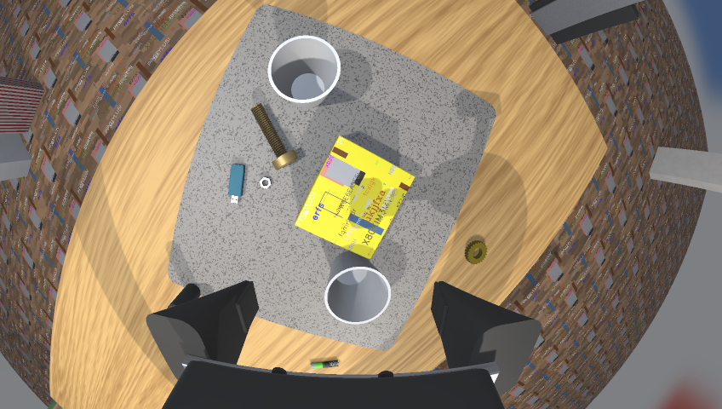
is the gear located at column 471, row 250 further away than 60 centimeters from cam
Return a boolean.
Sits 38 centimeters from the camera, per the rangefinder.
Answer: False
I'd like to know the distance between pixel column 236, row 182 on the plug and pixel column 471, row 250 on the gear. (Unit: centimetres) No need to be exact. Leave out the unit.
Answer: 33
